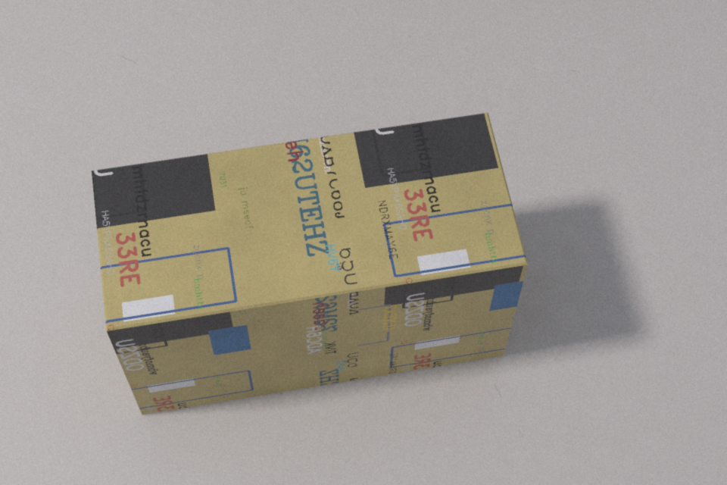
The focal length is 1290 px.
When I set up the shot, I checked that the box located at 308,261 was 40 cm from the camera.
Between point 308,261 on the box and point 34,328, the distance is 12.8 cm.
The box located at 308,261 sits 40 cm from the camera.
